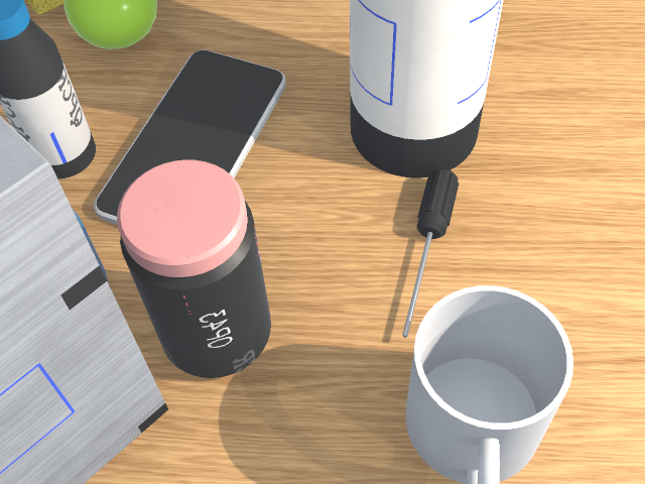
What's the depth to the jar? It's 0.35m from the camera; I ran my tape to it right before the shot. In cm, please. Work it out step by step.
Depth = 35.0 cm (as stated)
Answer: 35.0 cm
